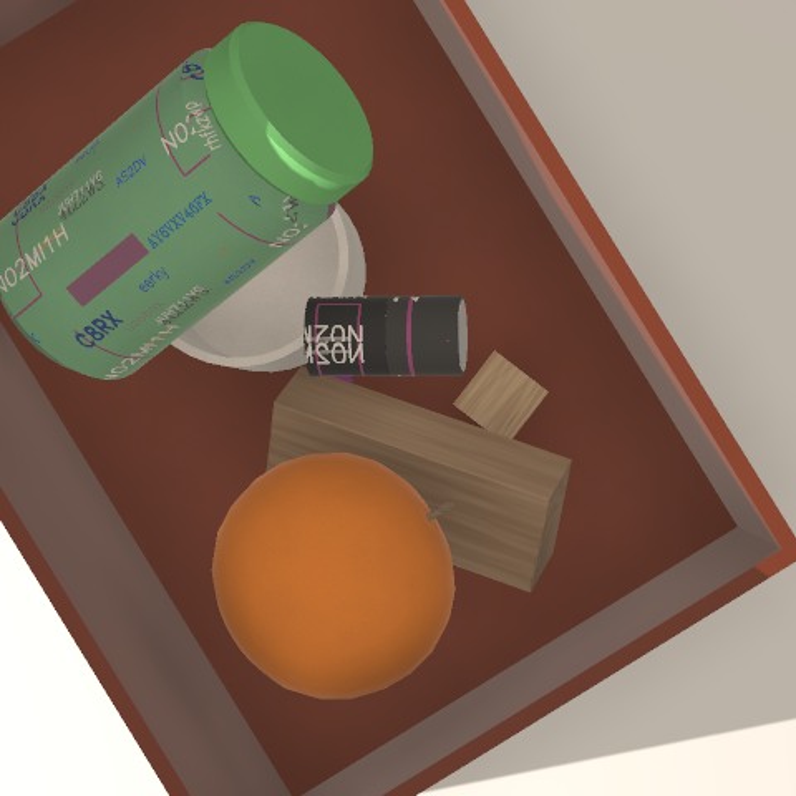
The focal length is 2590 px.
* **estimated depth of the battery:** 825 mm
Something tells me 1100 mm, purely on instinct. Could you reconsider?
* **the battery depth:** 825 mm
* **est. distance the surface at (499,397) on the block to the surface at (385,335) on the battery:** 101 mm
